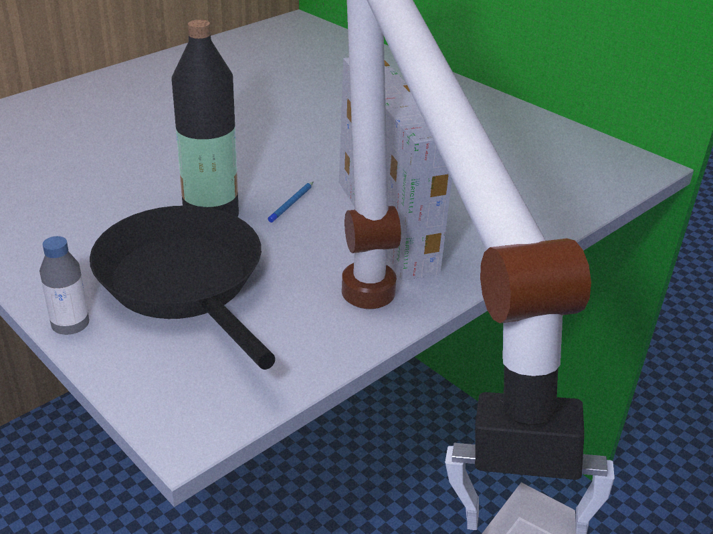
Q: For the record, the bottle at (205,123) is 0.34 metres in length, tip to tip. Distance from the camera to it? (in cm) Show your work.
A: True span: about 34.0 cm (your figure)
Opposite edges: (199, 19), (207, 206)
Span in the image = sqrt((207 - 199)^2 + (206 - 19)^2) = 187 px
Focal length: about 870 px
Depth = focal length * true span / span in the image = 870 * 34.0 / 187 = 158.2 cm
